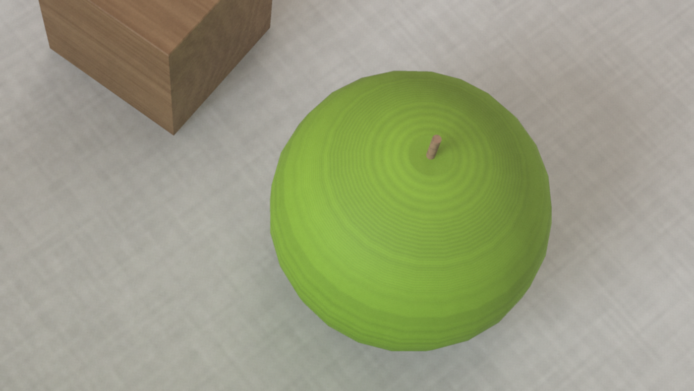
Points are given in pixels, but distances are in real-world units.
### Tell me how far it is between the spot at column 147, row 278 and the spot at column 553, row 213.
13.7 cm

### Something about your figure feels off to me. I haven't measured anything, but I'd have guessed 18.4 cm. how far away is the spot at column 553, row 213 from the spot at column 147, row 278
13.7 cm

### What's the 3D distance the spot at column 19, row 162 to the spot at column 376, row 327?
13.9 cm

